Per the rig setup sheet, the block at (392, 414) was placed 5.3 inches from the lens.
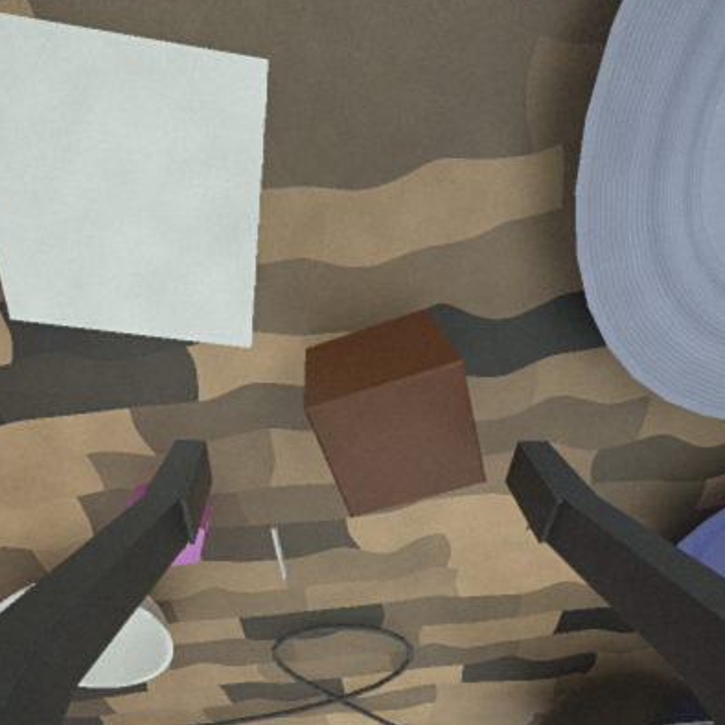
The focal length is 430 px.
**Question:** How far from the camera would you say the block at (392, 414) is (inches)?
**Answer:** Based on your figure, 5.3 inches.

